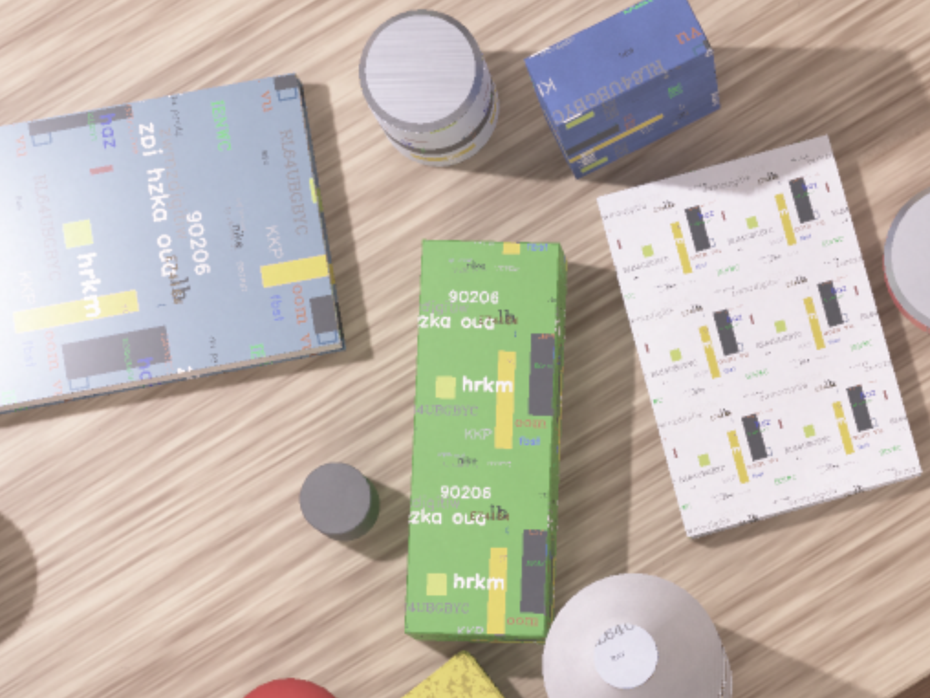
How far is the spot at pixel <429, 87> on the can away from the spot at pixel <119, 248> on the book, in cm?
21 cm
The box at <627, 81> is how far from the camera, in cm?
227 cm
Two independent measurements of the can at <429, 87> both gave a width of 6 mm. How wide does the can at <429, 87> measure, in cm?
I think there's been a mix-up: it looks like 6 cm, not 6 mm.
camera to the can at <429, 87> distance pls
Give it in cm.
233 cm
